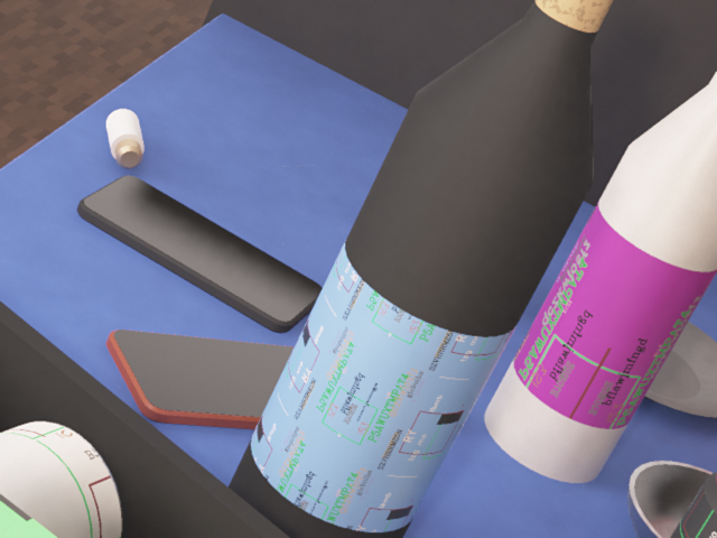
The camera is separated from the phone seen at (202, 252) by 114 cm.
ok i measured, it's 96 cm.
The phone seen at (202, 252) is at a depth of 96 cm.
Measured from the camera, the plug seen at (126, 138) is 102 cm away.
